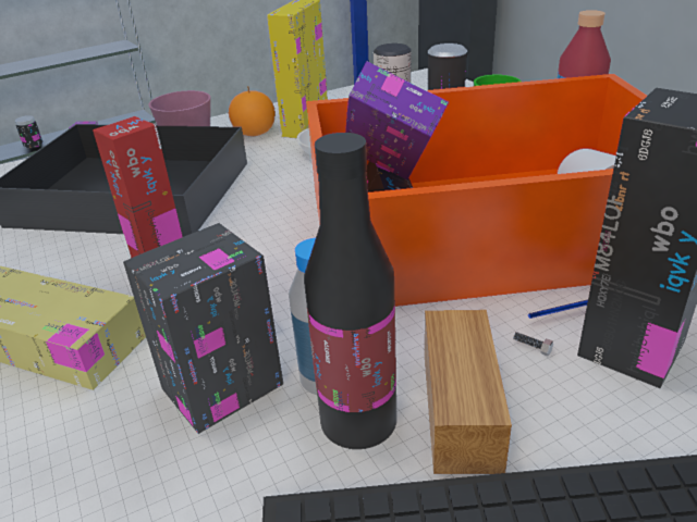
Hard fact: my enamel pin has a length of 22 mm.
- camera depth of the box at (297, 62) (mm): 899
